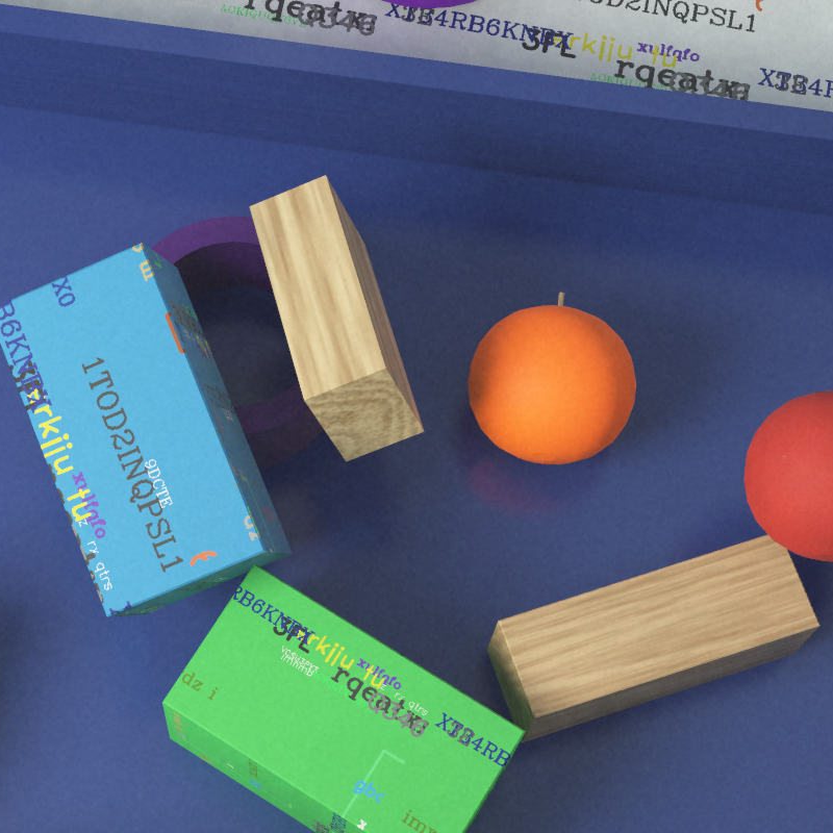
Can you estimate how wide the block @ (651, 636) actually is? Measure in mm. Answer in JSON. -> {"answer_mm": 52}
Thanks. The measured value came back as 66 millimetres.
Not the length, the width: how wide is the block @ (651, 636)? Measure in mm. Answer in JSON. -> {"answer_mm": 66}
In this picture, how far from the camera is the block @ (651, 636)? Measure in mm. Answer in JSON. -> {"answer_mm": 1130}
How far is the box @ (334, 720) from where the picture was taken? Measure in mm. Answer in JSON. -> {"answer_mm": 1089}
